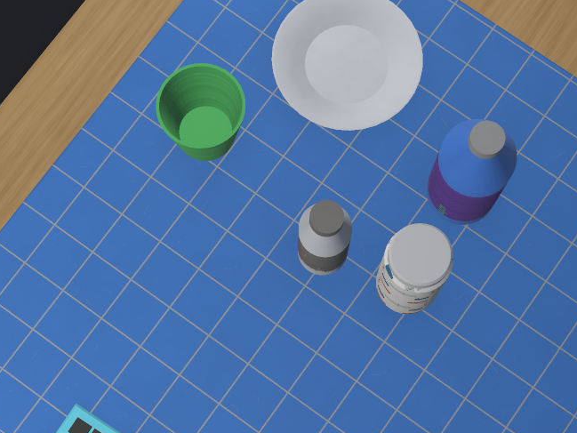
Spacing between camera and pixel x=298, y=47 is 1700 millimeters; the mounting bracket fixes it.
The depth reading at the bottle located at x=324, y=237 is 1493 millimeters.
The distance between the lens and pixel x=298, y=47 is 1700 millimeters.
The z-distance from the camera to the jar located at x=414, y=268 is 1461 millimeters.
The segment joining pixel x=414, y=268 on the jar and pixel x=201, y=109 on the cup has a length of 392 millimeters.
